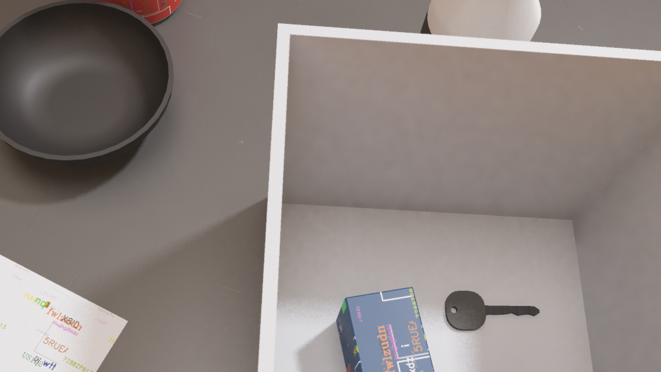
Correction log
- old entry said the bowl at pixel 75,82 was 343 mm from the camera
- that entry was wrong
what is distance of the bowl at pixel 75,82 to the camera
About 479 mm from the camera.
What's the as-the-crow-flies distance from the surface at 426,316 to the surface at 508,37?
About 166 mm, straight-line.
